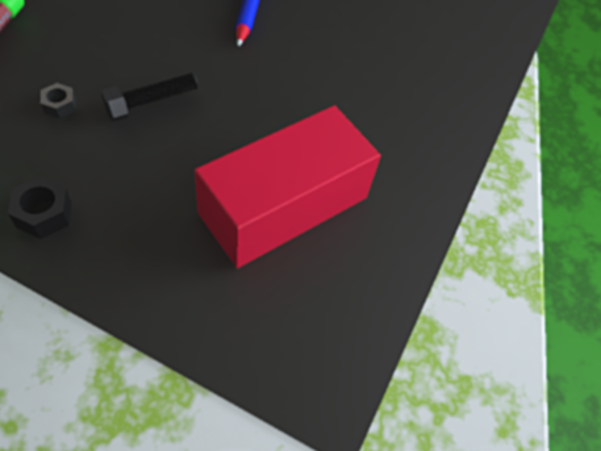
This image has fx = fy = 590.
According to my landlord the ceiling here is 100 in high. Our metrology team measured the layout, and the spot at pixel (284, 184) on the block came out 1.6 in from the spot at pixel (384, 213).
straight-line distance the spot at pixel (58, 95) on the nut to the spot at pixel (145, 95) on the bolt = 1.1 in.
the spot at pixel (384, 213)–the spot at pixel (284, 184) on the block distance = 1.6 in.
